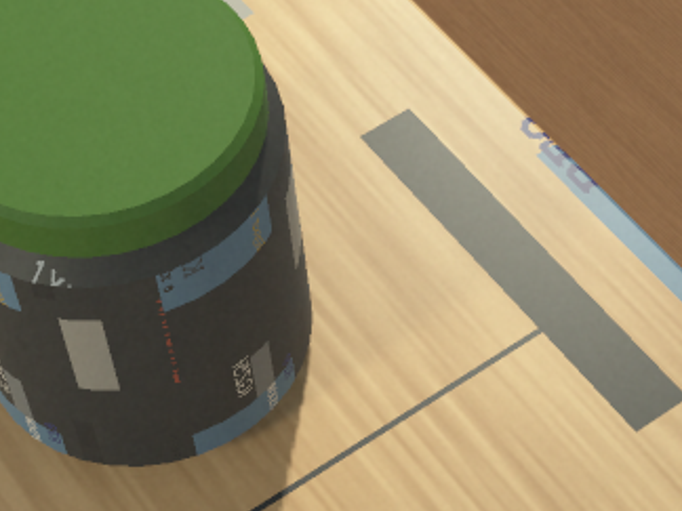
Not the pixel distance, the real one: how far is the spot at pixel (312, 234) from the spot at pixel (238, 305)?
0.088m
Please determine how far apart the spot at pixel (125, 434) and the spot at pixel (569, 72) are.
1.317m
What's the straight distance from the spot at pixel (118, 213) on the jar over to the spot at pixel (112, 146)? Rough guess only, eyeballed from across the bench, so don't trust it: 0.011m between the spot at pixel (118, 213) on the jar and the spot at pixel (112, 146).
0.02m
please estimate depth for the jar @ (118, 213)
0.512m
